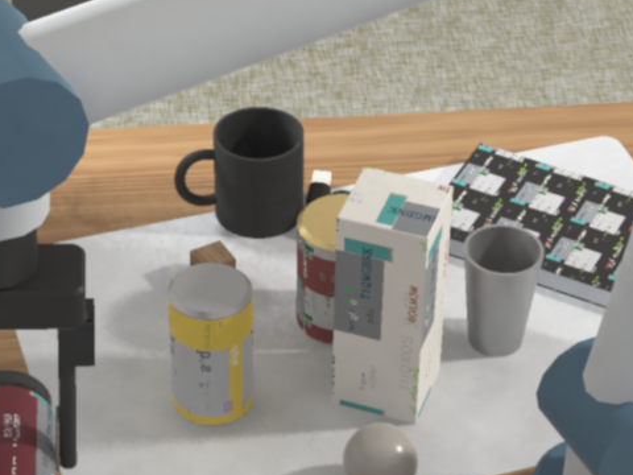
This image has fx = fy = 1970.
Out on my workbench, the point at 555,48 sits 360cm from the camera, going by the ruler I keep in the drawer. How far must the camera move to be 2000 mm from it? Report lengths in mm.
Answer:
Going by the figure you gave, it's 1600 mm.
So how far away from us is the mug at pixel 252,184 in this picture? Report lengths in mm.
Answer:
1698 mm from the camera.
